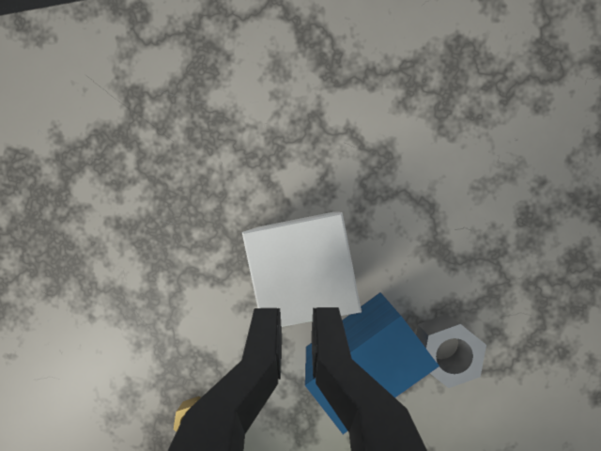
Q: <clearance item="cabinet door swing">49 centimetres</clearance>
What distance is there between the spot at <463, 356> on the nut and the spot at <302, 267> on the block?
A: I get 11.7 centimetres.
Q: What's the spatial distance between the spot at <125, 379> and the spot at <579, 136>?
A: Close to 31.3 centimetres.
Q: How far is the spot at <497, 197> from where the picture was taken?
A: Maybe 18 centimetres.
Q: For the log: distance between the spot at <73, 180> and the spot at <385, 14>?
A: It comes to 21.2 centimetres.
